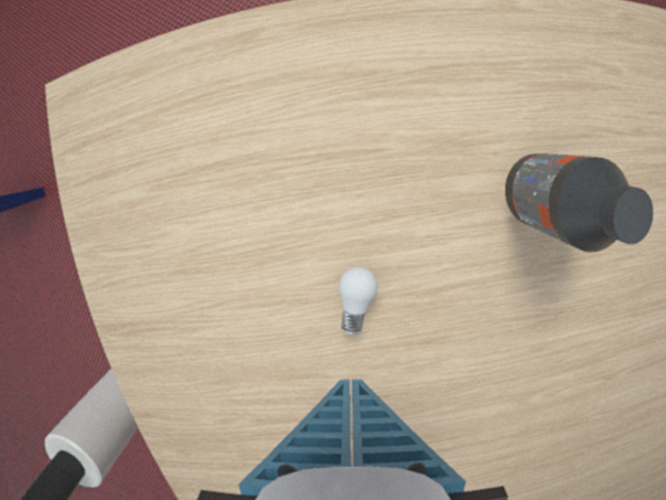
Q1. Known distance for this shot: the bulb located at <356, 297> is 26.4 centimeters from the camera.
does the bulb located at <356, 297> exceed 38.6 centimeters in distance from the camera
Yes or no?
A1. no

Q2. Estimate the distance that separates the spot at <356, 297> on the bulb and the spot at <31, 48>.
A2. about 173.4 centimeters

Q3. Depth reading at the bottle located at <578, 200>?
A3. about 17.7 centimeters

